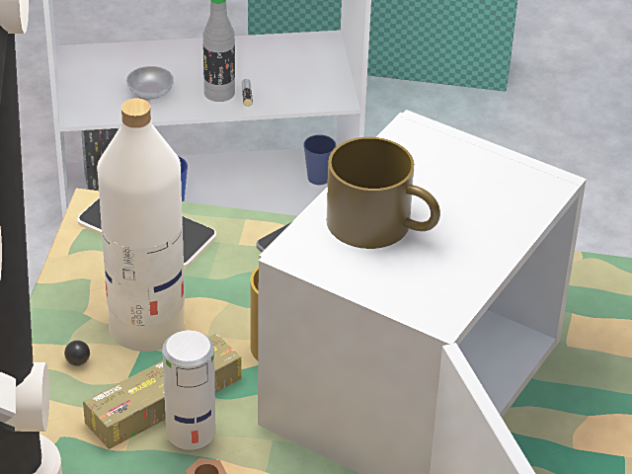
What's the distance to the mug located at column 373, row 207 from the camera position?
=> 175cm
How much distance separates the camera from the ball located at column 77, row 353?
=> 196cm
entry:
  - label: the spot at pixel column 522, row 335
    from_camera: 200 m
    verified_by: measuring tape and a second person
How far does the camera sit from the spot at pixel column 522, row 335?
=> That 200 m doesn't fit this picture. I'd estimate 202cm.
